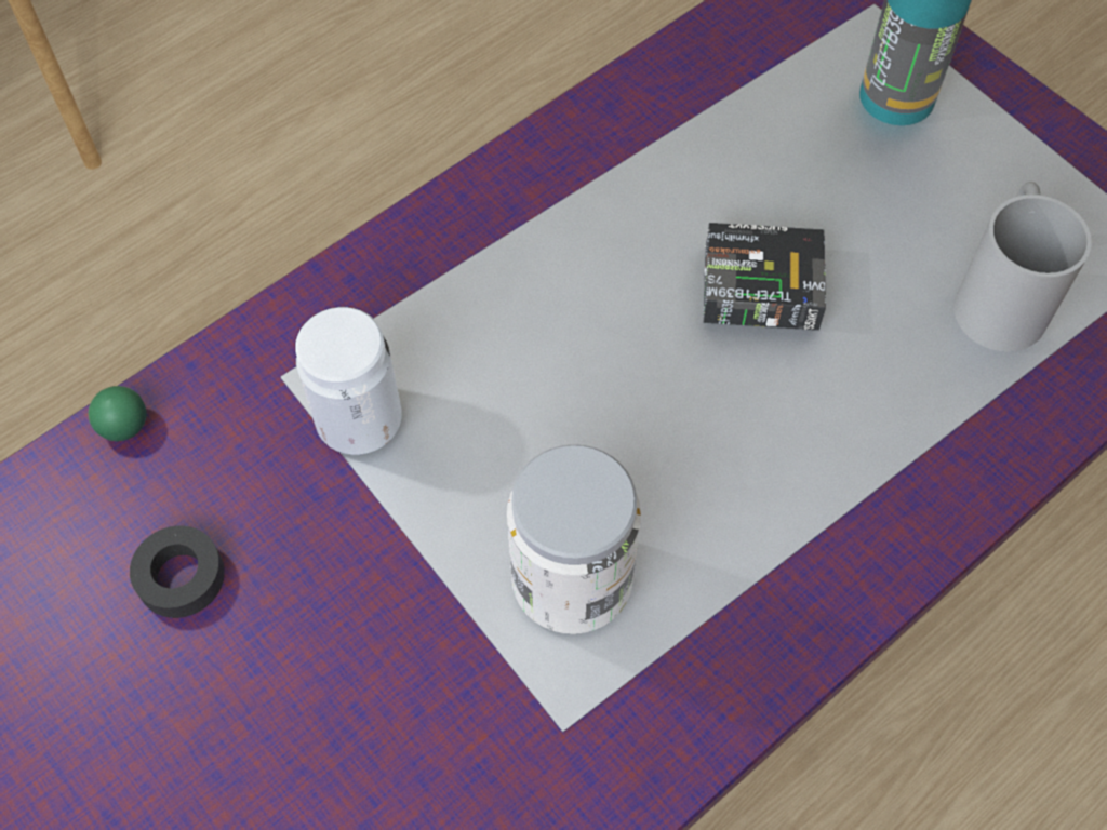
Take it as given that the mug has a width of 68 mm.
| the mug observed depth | 973 mm |
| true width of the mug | 68 mm |
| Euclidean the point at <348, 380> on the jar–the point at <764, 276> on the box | 327 mm |
